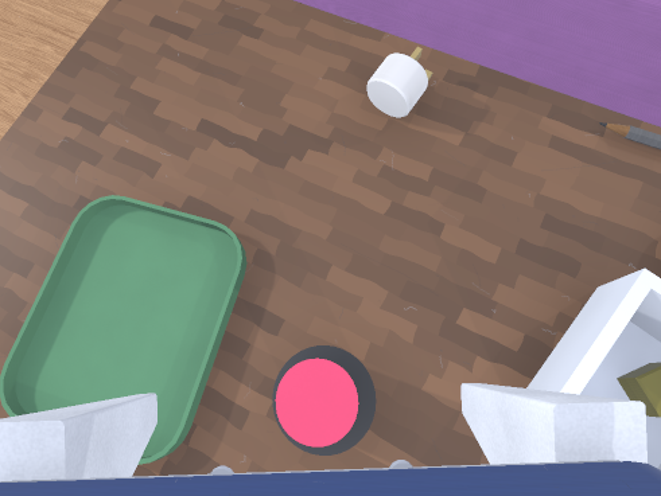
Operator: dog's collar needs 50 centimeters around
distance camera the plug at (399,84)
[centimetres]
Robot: It's about 32.4 centimeters away.
